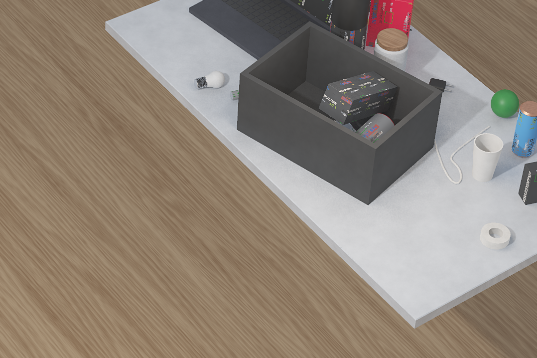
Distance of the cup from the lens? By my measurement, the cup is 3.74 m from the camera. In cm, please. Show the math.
Depth = 374.0 cm (given)
No estimate is needed, so the answer is 374.0 cm.
